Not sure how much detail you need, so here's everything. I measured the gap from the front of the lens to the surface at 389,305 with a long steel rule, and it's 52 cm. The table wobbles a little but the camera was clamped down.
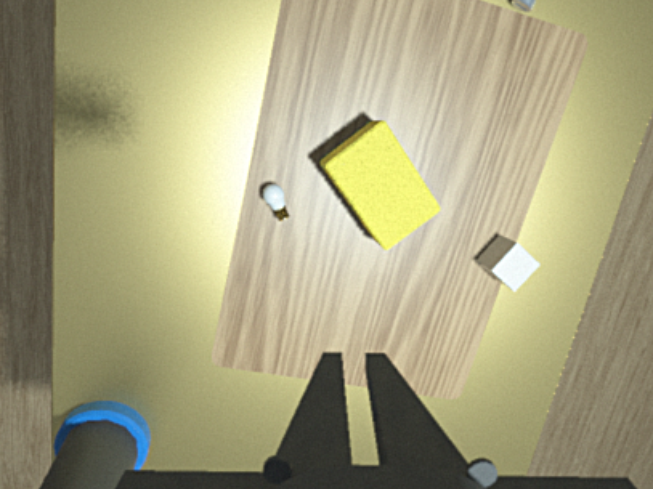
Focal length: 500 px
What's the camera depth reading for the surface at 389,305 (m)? 0.52 m from the camera.
